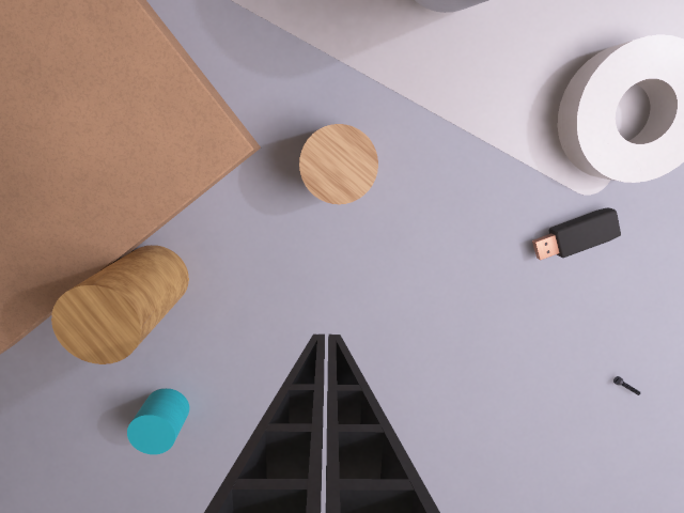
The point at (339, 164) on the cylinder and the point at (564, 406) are 0.23 meters apart.
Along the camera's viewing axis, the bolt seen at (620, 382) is 0.28 meters out.
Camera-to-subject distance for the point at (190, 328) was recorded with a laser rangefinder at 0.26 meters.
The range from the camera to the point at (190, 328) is 0.26 meters.
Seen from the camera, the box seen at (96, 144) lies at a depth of 0.2 meters.
